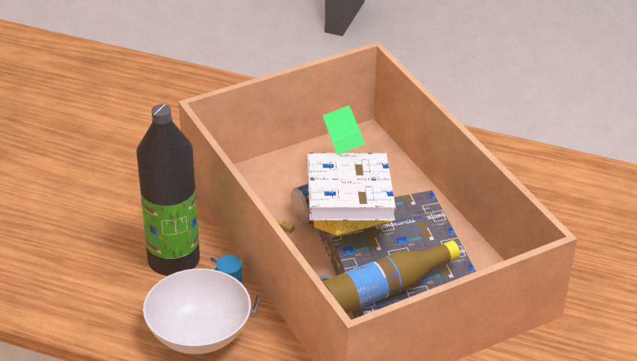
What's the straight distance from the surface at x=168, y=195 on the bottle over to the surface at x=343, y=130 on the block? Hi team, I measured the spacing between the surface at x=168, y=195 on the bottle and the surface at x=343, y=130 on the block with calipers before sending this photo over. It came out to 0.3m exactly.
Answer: Straight-line distance, the surface at x=168, y=195 on the bottle to the surface at x=343, y=130 on the block: 0.3m.
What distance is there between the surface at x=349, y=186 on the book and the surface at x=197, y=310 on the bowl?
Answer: A string stretched from the surface at x=349, y=186 on the book to the surface at x=197, y=310 on the bowl would measure 0.3m.
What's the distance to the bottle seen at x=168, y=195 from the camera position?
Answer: The camera is separated from the bottle seen at x=168, y=195 by 1.8m.
